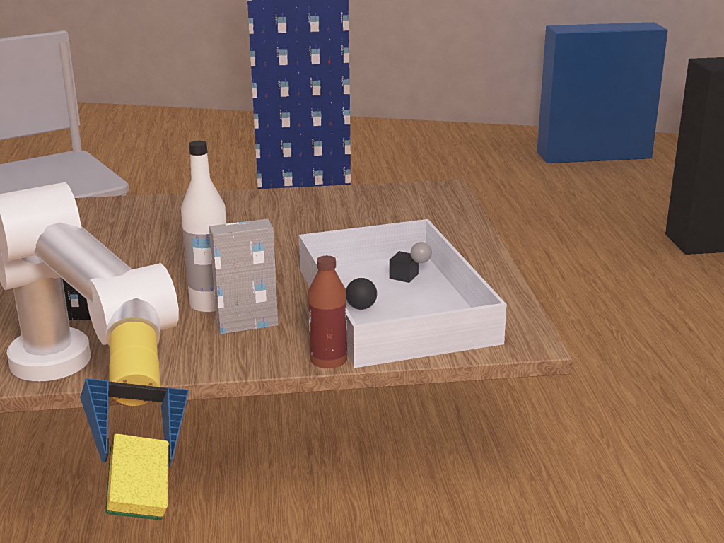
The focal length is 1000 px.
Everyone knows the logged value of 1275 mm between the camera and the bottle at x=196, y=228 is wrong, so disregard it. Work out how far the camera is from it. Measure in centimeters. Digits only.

171.9

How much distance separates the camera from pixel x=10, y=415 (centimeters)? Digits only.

272.3

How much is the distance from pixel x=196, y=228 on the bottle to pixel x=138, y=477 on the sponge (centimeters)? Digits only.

61.2

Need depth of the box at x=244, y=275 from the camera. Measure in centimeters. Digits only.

168

